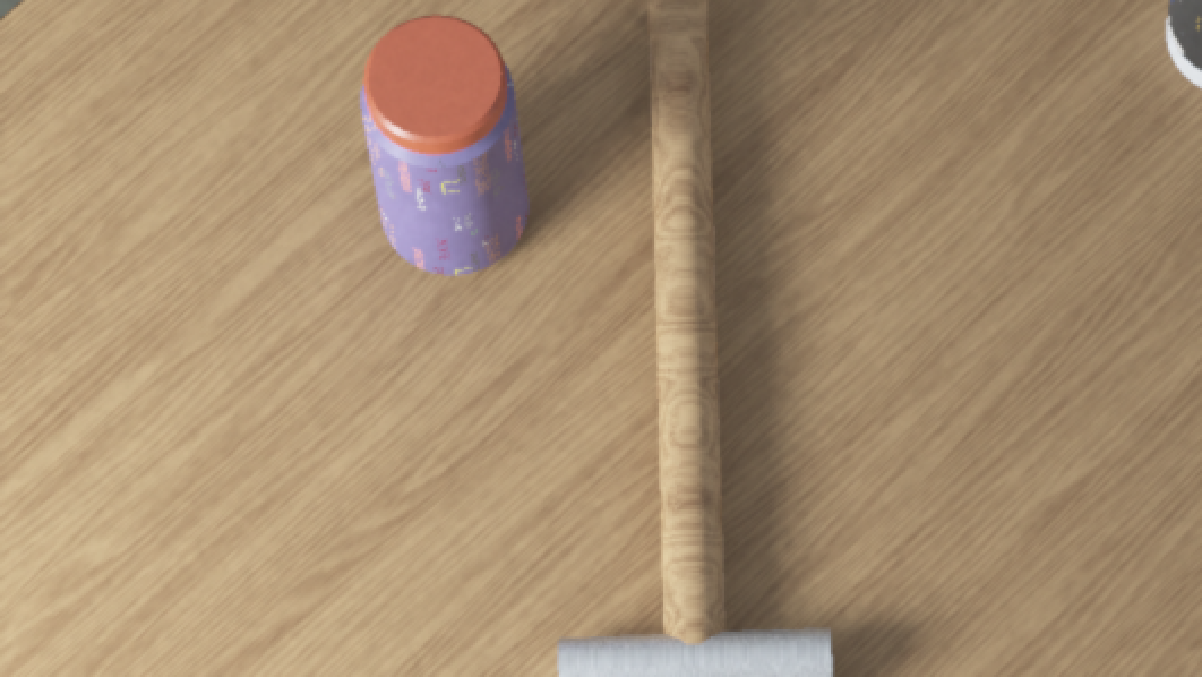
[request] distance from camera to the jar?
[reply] 2.42 m
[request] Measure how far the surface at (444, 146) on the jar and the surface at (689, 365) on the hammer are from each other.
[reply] 0.15 m
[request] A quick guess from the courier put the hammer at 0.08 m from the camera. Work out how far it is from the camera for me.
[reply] 2.49 m
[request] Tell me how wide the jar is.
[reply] 0.06 m
